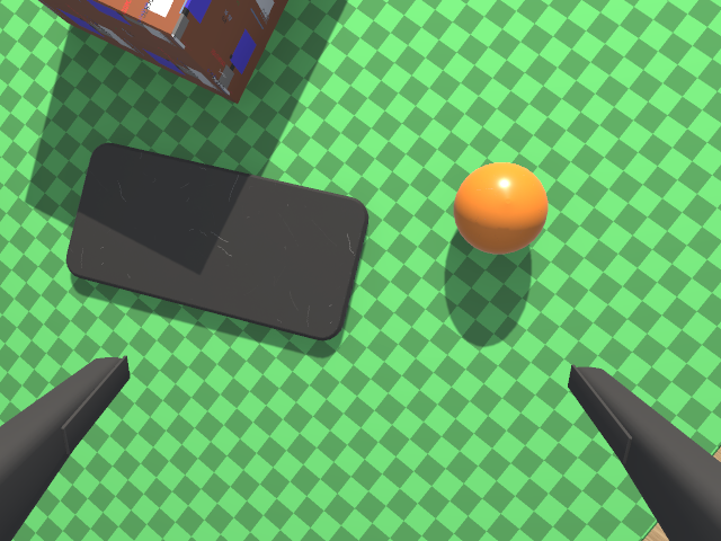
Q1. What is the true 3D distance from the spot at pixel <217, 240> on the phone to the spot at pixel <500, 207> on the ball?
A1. I get 144 millimeters.

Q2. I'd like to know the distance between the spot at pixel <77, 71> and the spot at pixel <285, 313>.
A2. About 184 millimeters, straight-line.

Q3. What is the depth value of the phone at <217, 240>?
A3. Depth: 267 millimeters.

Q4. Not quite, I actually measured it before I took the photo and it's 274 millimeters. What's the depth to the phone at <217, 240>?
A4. You said it's 274 millimeters.

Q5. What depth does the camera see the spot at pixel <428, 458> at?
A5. Depth: 267 millimeters.

